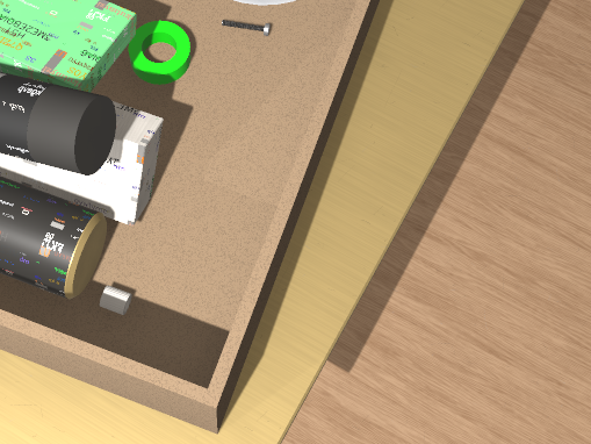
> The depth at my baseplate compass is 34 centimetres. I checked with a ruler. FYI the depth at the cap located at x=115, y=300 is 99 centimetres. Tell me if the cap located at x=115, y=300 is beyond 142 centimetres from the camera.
no
